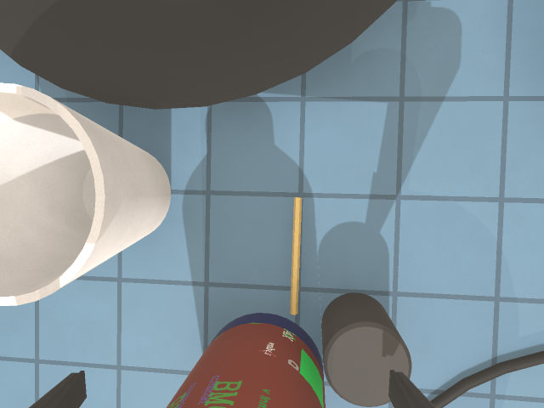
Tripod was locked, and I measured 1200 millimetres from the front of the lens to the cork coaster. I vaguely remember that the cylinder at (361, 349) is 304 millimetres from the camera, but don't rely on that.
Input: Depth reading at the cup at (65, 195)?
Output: 190 millimetres.
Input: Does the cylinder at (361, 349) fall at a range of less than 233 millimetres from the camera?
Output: Yes.
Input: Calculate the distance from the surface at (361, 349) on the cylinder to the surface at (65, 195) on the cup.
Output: 155 millimetres.
